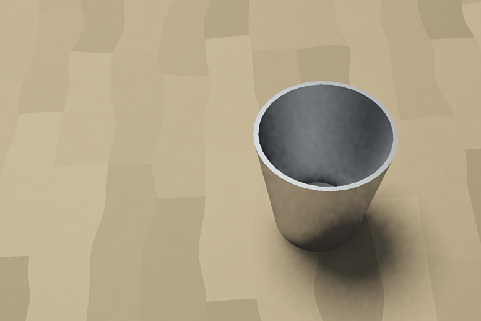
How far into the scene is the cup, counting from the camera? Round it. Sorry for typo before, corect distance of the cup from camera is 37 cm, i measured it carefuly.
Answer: 37 cm.
